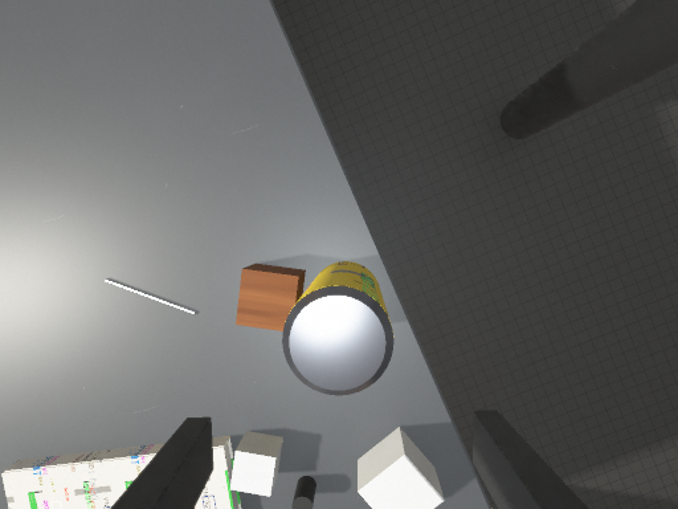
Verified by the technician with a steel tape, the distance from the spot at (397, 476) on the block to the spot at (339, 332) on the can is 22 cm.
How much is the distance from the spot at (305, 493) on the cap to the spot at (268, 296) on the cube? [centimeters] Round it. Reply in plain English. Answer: I get 21 cm.
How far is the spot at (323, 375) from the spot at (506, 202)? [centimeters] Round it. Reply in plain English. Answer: It comes to 122 cm.
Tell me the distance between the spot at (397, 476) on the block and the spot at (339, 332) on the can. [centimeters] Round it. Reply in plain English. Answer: It comes to 22 cm.
